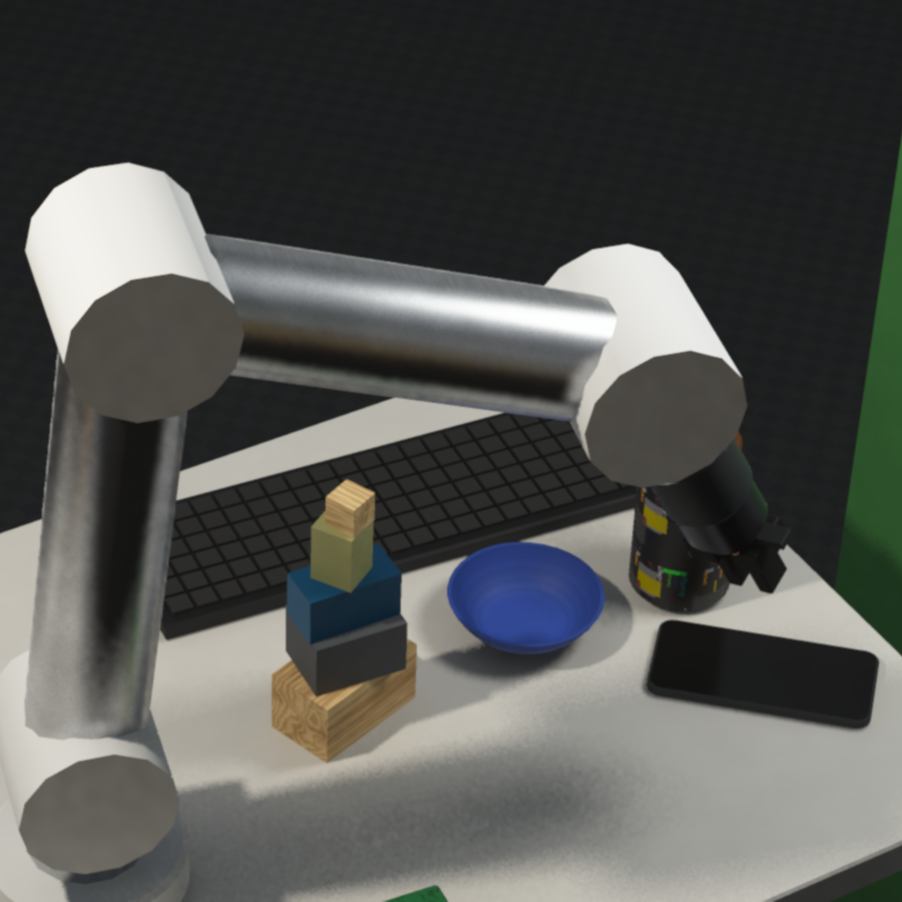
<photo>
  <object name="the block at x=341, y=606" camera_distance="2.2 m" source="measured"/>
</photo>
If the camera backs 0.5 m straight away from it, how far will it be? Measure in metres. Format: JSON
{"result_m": 2.7}
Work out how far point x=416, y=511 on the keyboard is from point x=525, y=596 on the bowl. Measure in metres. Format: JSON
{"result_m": 0.12}
